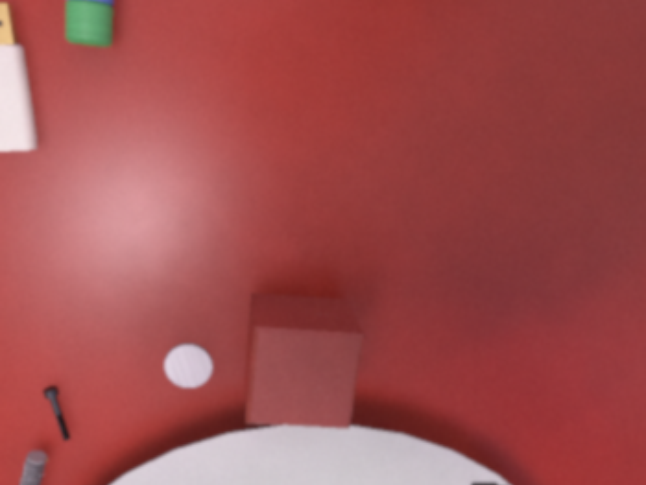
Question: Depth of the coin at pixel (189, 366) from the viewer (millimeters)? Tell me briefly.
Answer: 208 mm or so.

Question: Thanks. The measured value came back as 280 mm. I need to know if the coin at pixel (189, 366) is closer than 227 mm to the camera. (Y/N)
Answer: N

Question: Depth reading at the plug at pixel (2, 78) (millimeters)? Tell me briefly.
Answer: The depth is 228 mm.

